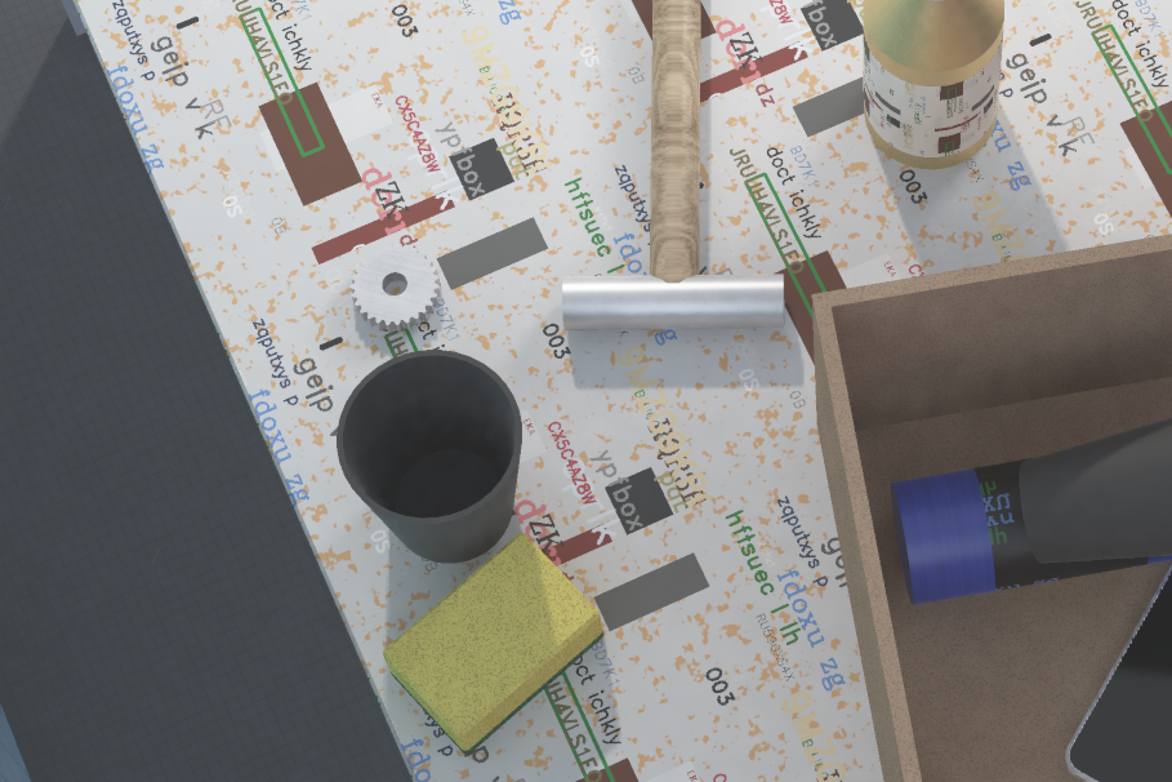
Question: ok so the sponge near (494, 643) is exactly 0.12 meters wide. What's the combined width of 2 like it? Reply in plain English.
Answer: It works out to 0.24 meters.

